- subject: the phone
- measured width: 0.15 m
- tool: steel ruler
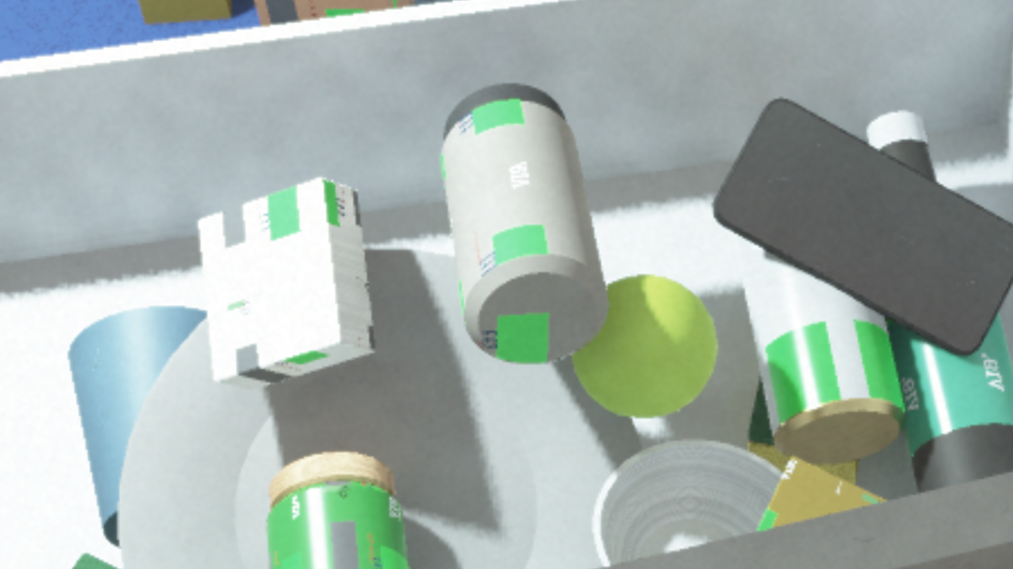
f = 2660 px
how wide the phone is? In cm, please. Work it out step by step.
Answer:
Physical span ≈ 15.0 cm (given)
Answer: 15.0 cm
